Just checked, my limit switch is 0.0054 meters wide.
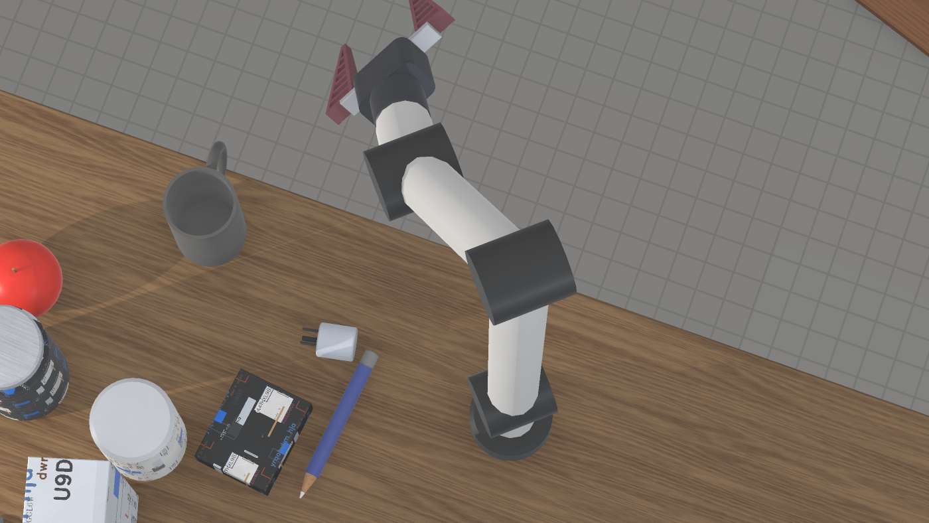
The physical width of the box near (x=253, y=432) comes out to 0.07 meters.
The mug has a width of 0.07 meters.
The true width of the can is 0.07 meters.
